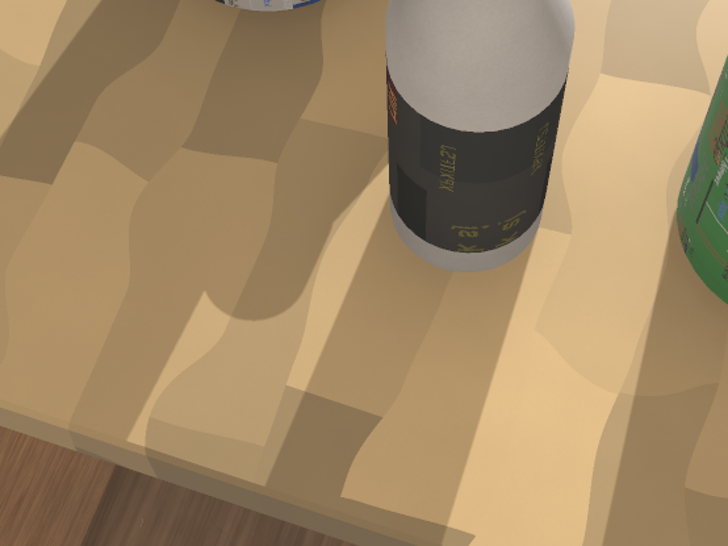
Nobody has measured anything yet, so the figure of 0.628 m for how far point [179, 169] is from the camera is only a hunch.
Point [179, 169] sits 0.489 m from the camera.
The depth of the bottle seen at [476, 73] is 0.367 m.
